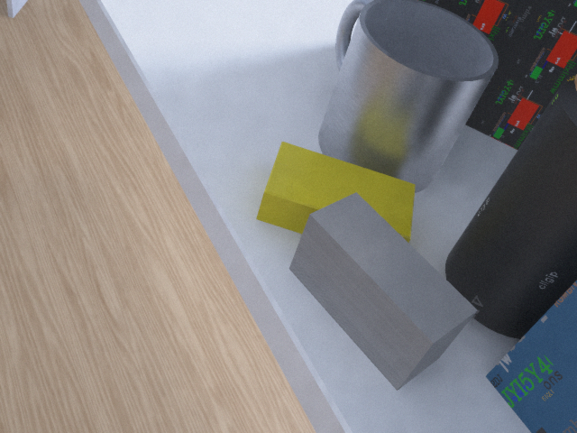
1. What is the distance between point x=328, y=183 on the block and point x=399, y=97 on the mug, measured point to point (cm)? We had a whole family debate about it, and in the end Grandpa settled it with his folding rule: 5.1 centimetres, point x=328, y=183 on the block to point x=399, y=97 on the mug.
5.1 centimetres
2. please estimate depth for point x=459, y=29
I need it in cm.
32 centimetres
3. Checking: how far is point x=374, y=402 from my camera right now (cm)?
24.1 centimetres
